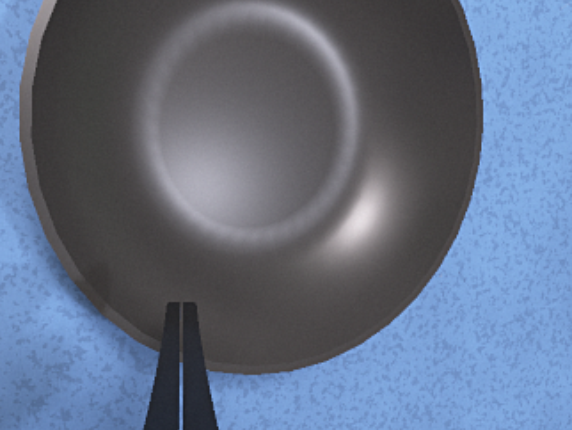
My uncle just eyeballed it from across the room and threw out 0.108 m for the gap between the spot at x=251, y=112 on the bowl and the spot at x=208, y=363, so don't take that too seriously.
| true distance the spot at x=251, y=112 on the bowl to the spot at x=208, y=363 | 0.085 m |
